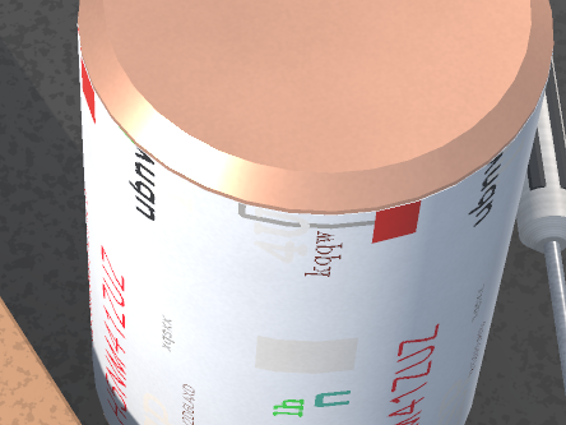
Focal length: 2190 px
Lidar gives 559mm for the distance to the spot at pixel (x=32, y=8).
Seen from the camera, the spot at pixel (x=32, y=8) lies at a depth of 559mm.
